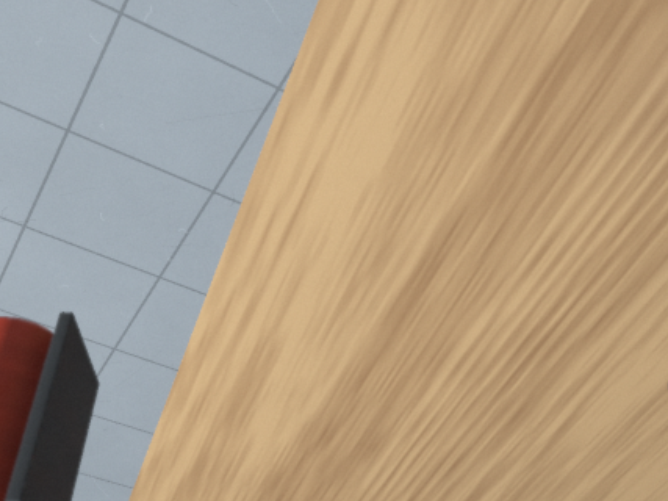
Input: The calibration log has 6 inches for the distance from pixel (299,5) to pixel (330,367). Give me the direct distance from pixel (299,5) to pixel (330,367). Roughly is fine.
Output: 6 inches.
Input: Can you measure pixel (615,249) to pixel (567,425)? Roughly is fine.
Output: Around 4 inches.
